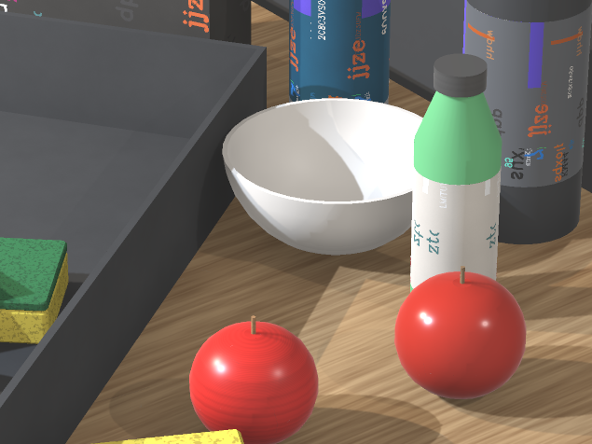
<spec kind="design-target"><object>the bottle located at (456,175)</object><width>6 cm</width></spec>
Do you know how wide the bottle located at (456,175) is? About 5 cm across.
